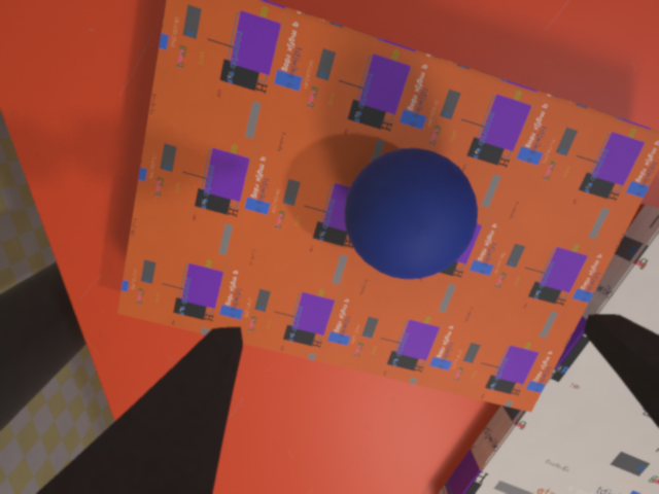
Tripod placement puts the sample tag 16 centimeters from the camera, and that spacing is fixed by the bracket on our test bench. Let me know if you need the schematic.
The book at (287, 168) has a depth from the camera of 20.6 centimeters.
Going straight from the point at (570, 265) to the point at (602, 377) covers 8.9 centimeters.
